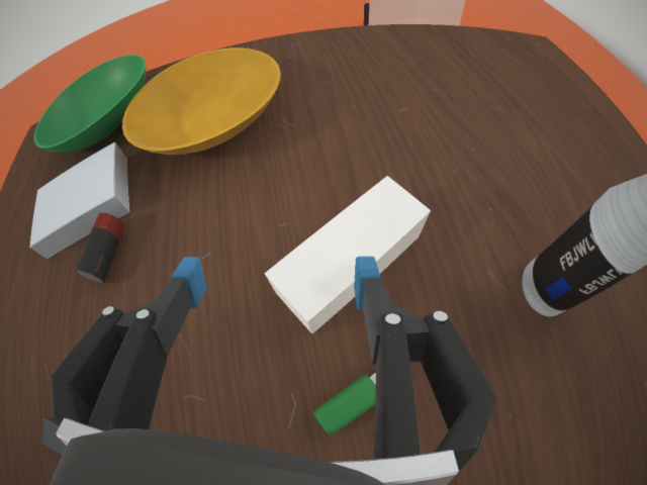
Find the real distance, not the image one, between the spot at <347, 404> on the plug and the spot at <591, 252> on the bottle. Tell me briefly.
~15.3 centimeters
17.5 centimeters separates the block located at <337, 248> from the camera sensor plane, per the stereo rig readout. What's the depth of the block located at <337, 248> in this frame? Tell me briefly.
Using the given value, 17.5 centimeters.
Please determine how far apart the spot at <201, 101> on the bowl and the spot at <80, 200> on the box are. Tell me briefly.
Straight line: 15.9 centimeters.
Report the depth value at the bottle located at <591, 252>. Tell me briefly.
12.2 centimeters from the camera.
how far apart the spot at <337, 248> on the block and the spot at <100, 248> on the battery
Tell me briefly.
Straight line: 17.6 centimeters.
